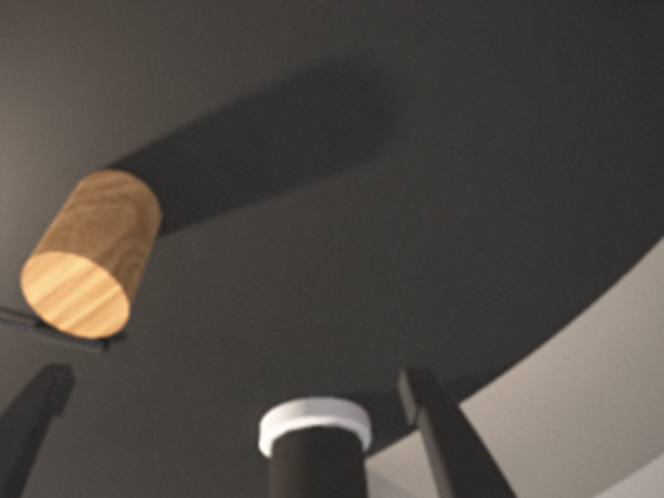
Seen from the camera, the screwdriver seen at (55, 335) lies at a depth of 266 millimeters.
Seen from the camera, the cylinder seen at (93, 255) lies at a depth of 162 millimeters.
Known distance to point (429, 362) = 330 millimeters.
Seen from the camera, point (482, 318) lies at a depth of 306 millimeters.
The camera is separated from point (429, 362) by 330 millimeters.
